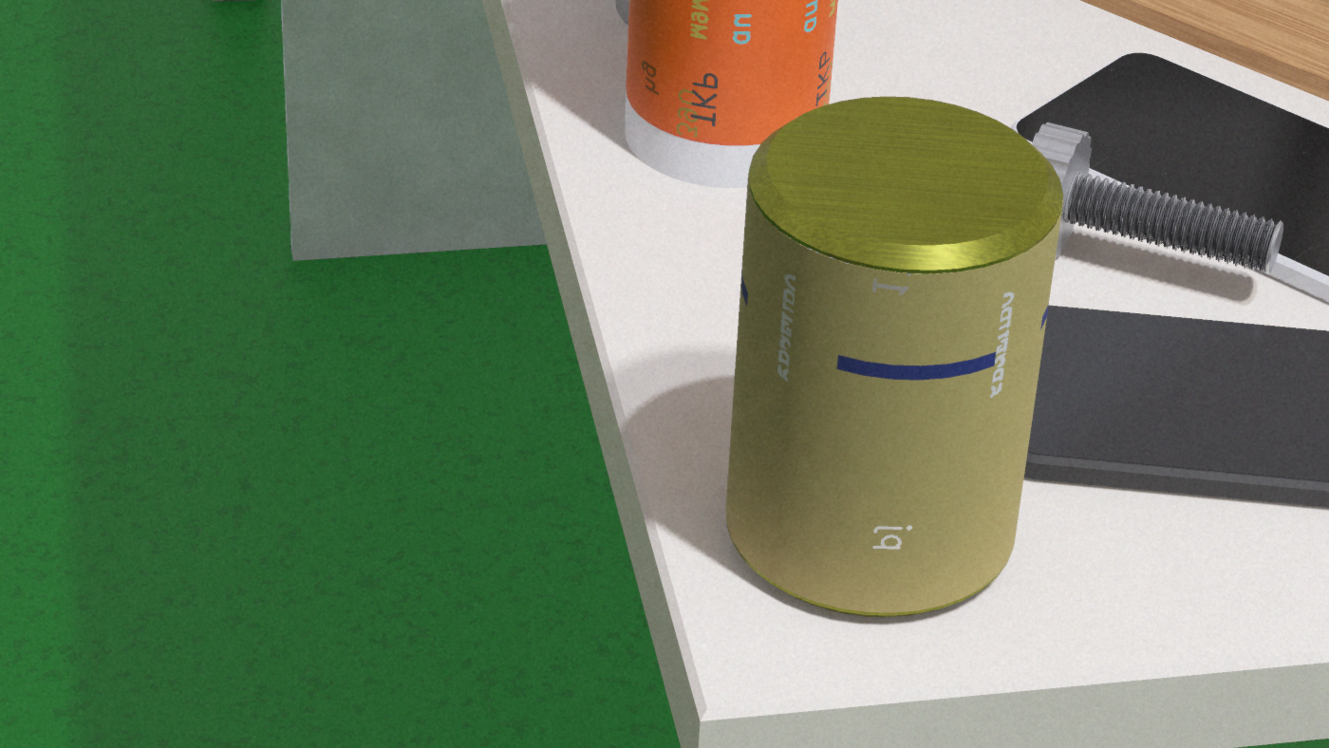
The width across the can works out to 7.3 centimeters.
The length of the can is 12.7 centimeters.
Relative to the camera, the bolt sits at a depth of 82.8 centimeters.
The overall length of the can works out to 12.7 centimeters.
